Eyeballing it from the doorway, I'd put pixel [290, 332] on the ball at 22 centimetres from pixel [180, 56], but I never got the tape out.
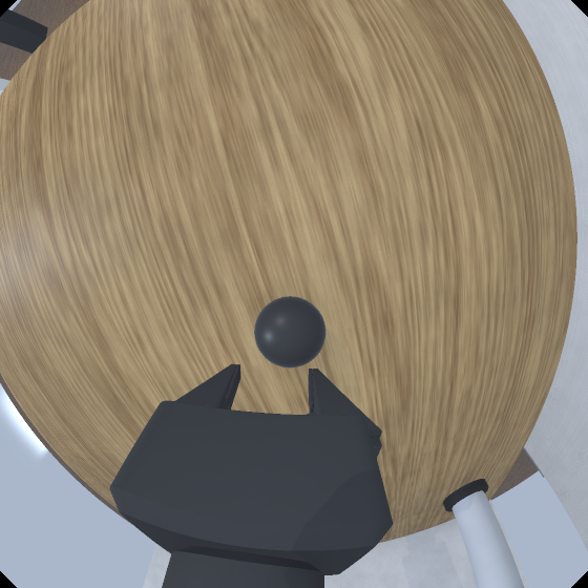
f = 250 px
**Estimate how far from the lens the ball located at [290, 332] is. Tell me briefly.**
The ball located at [290, 332] sits 12.8 centimetres from the camera.

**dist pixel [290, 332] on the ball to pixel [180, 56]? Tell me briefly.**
Between pixel [290, 332] on the ball and pixel [180, 56], the distance is 20.7 centimetres.

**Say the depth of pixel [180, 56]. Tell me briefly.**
The depth of pixel [180, 56] is 10.8 centimetres.

